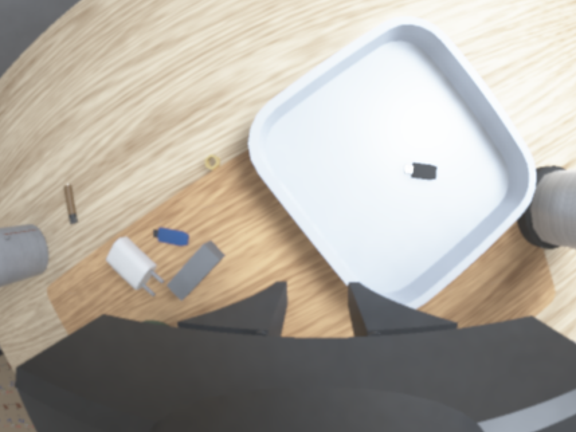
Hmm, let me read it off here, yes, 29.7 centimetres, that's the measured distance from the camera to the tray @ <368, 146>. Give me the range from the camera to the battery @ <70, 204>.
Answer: 32.8 centimetres
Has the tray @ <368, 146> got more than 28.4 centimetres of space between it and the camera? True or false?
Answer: true
